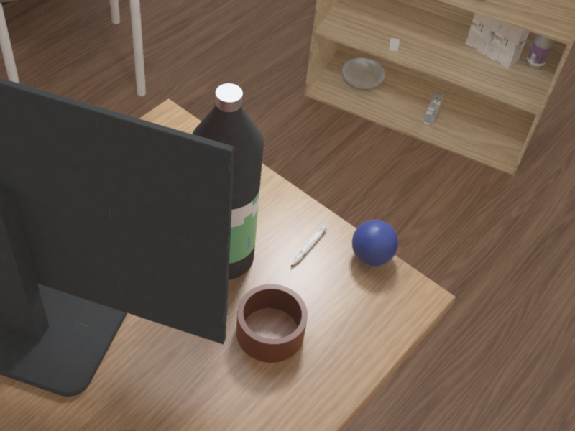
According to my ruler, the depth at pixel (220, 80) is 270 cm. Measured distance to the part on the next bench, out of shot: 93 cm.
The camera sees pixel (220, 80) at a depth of 270 cm.
